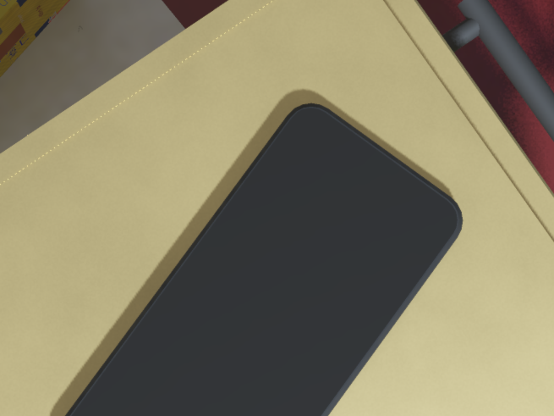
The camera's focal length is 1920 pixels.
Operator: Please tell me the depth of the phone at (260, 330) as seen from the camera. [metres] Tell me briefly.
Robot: Around 0.638 meters.
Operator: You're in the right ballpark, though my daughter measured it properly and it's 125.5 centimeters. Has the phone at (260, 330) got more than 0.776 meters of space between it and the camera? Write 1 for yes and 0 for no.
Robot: 1
